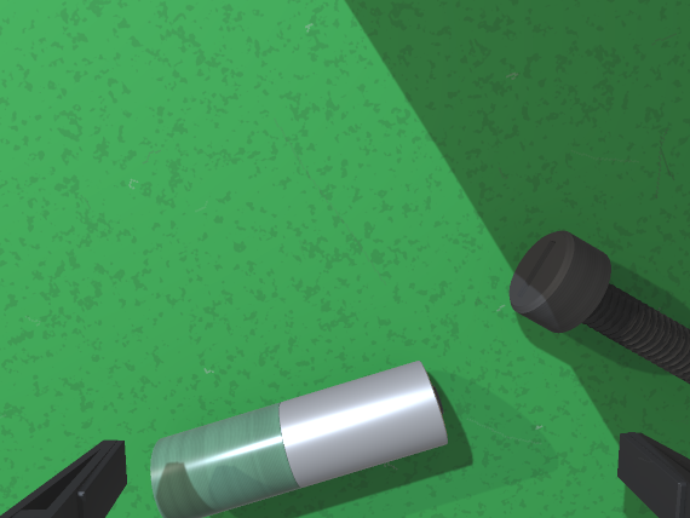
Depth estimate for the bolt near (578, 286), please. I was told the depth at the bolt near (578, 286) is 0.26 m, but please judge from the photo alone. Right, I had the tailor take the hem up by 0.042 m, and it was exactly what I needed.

0.117 m.

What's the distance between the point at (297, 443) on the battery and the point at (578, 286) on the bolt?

0.073 m.

